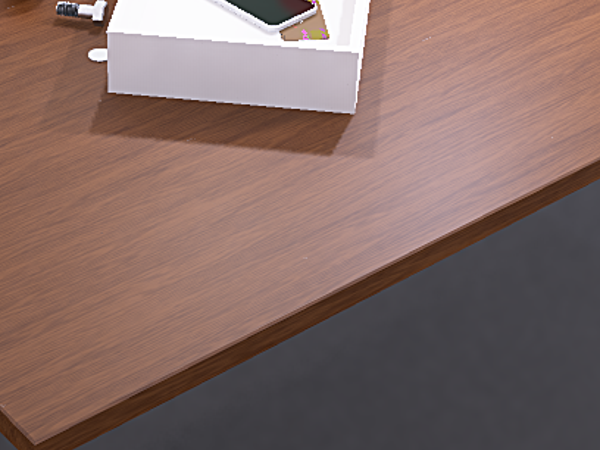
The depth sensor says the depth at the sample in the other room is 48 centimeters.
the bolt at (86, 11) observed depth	203 centimeters.
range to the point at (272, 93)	191 centimeters.
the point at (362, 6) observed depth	194 centimeters.
